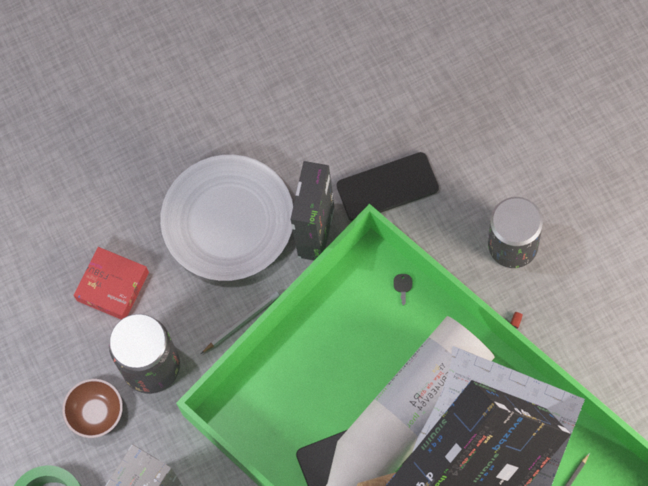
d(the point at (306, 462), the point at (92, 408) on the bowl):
0.32 meters.
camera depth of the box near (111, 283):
2.65 meters.
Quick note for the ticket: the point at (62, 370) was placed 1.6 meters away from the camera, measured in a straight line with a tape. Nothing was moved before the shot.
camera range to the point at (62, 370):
1.6 meters.
